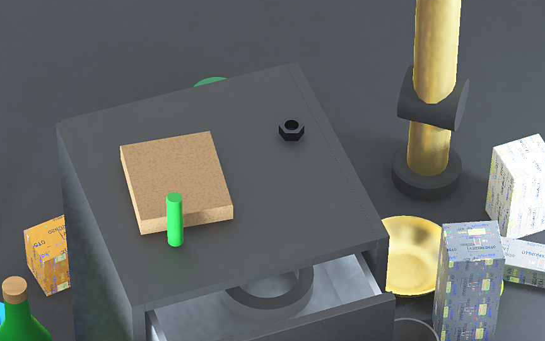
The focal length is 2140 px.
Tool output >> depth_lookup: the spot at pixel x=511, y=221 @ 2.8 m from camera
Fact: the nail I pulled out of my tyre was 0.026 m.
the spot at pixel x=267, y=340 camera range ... 2.15 m
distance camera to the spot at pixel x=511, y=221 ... 2.8 m
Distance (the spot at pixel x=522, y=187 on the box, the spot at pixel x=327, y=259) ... 0.62 m
